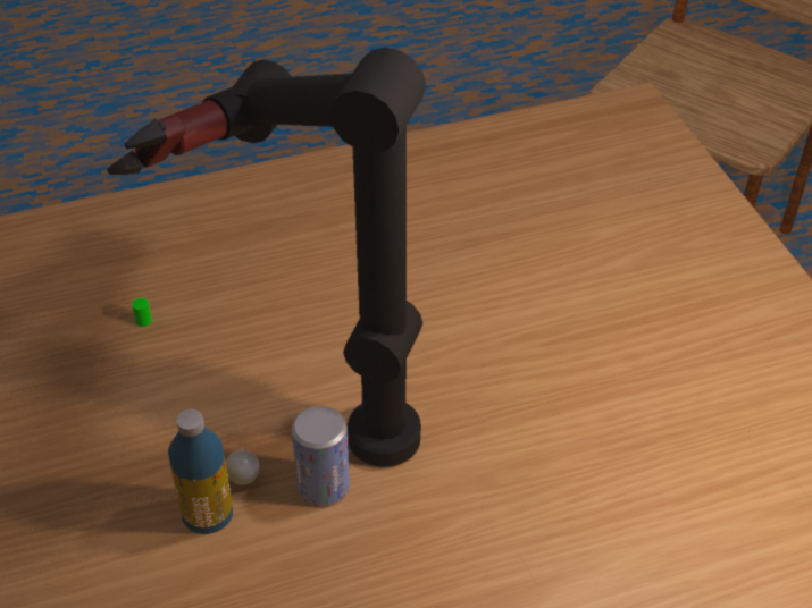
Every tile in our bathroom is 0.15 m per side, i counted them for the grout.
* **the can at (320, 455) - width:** 0.06 m.
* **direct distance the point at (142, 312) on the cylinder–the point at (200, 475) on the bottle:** 0.39 m.
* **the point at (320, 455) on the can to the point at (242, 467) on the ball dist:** 0.13 m.
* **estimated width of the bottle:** 0.06 m.
